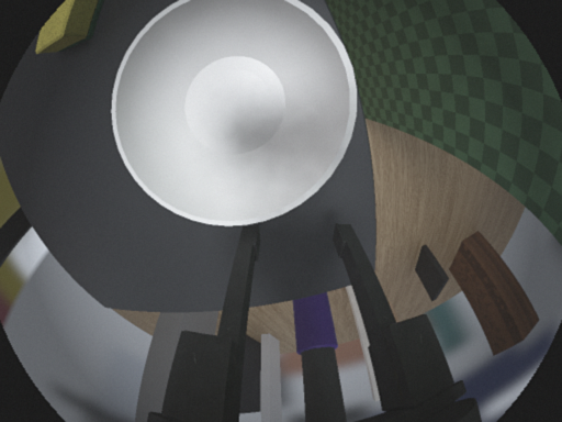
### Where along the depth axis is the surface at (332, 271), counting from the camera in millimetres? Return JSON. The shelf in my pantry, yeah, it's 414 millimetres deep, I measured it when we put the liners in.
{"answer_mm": 178}

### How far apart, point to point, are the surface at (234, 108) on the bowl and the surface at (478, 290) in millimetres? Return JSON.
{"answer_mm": 2827}

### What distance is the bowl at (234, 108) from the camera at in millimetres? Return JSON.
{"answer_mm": 90}

